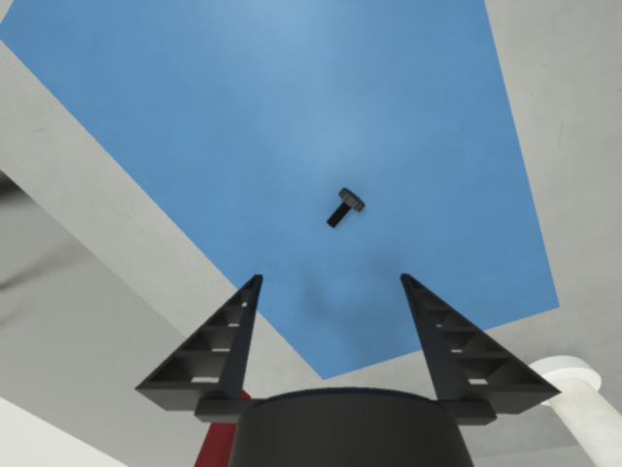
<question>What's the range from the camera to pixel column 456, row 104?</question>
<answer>around 19.1 centimetres</answer>
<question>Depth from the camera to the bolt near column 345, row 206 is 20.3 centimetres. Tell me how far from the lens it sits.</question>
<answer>20.3 centimetres</answer>
